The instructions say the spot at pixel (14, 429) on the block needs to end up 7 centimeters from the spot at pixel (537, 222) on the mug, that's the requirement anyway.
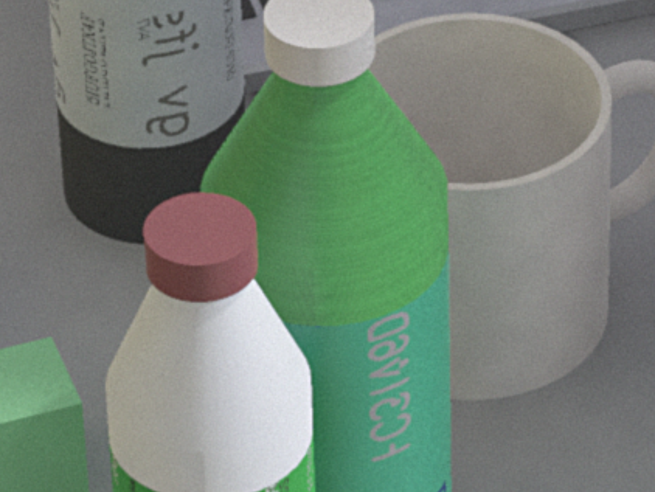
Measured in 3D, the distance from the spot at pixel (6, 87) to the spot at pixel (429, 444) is 29 centimeters.
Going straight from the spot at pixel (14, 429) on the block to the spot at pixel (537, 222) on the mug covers 17 centimeters.
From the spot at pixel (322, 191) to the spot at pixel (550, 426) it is 19 centimeters.
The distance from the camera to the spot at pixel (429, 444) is 145 centimeters.
